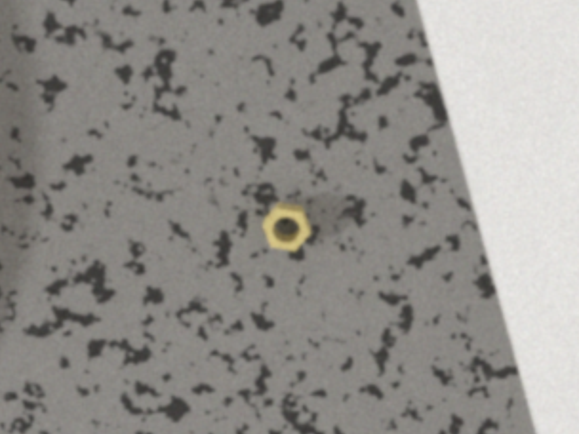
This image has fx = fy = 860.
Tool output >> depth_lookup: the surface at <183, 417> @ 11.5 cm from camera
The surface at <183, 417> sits 11.5 cm from the camera.
